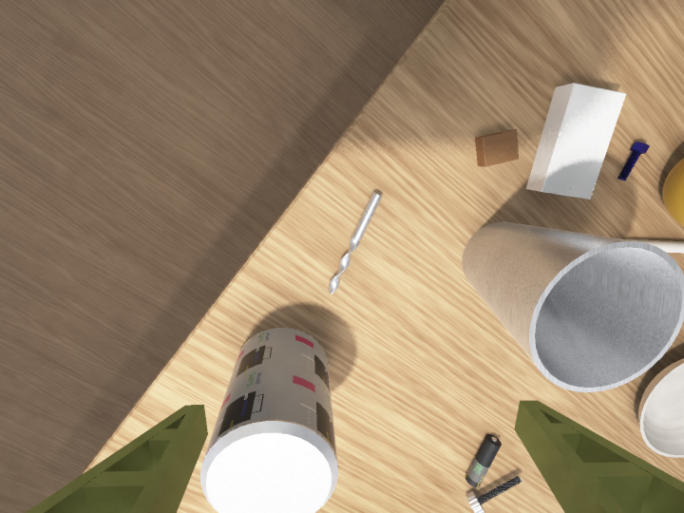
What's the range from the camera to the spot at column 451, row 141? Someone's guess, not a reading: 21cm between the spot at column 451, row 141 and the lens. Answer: Looks like 25.8cm.
